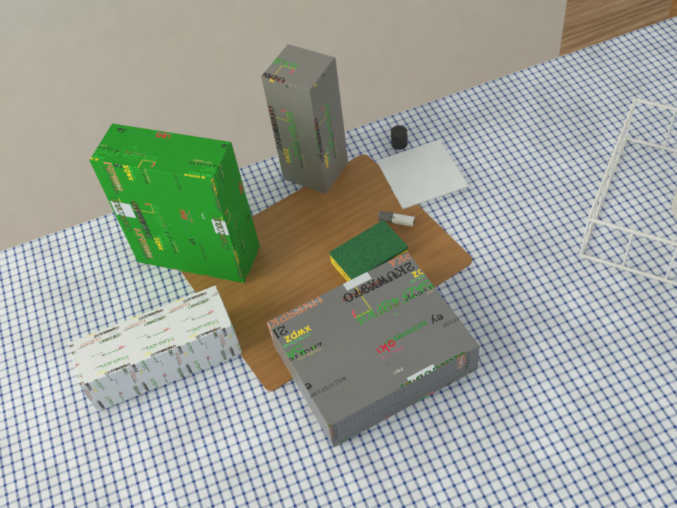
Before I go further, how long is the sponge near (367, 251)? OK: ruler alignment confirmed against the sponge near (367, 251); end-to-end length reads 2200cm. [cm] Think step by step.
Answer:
2200cm can't be right, so I'll go by the picture.
Depth ~ 114.0 cm
Endpoints: (338, 269), (397, 234)
Span in the image = sqrt((397 - 338)**2 + (269 - 234)**2) = 69 px
Focal length ~ 850 px
Physical span = depth * span in the image / focal length = 114.0 * 69 / 850 = 9.3 cm
